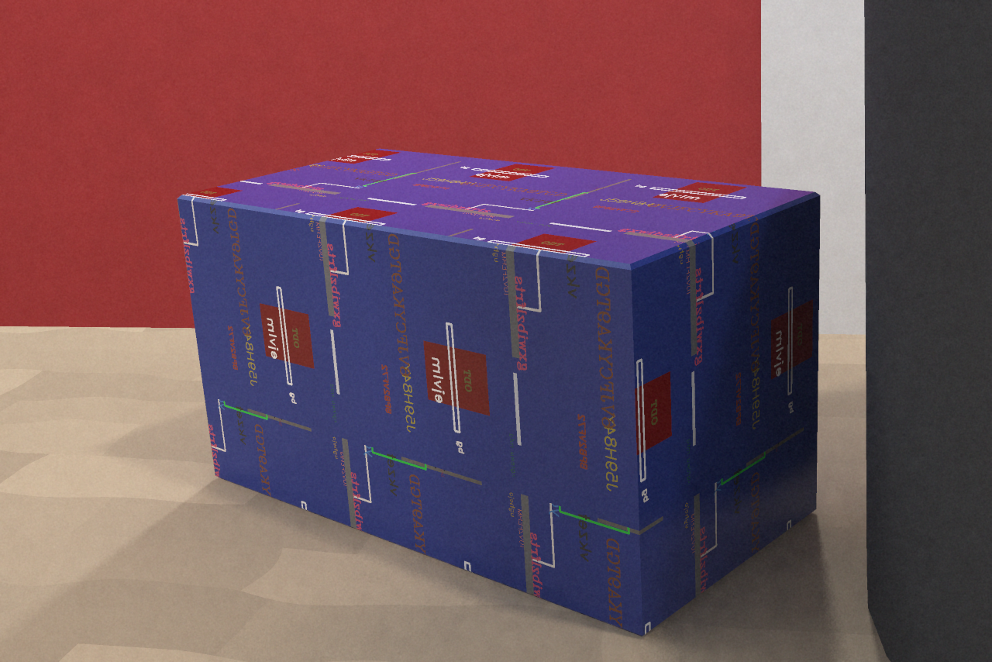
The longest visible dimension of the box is 144 mm.
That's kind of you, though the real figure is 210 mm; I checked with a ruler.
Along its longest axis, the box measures 210 mm.
